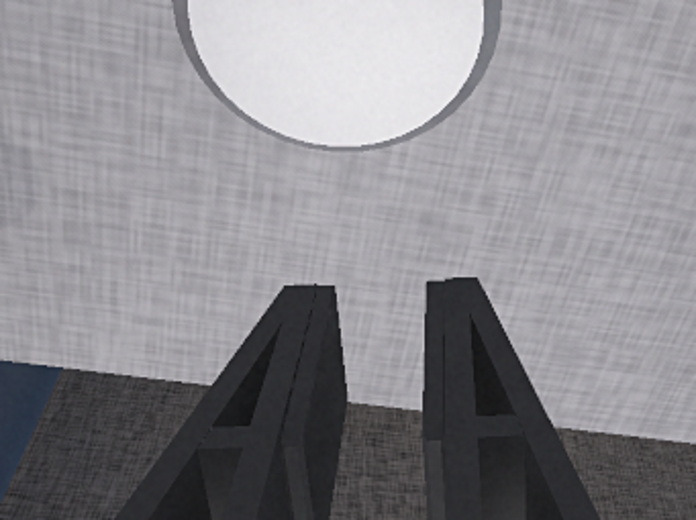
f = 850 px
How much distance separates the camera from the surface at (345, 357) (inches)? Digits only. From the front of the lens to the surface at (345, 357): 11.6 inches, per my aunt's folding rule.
11.6
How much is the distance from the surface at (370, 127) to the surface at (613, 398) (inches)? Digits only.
8
